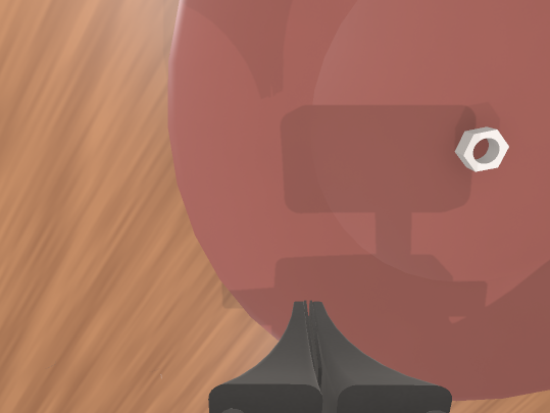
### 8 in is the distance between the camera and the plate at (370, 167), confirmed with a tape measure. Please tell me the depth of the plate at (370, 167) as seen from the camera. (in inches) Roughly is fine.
8 in

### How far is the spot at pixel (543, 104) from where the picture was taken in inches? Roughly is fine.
About 8 in

